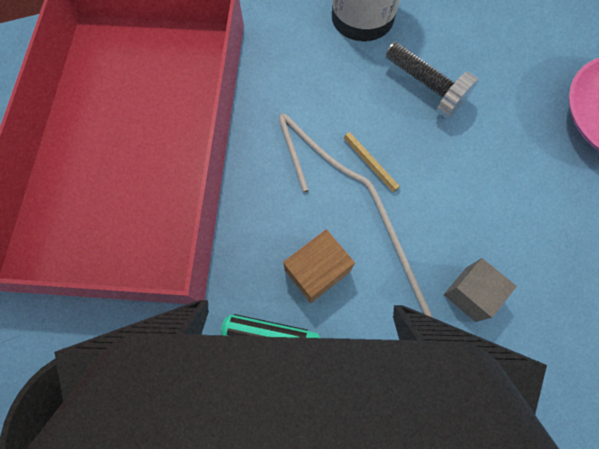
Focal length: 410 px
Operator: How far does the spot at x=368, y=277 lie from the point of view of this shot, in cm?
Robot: 31.3 cm
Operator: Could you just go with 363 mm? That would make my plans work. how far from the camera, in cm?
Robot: 31.3 cm
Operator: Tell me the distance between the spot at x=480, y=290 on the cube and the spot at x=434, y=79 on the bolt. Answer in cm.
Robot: 17.6 cm
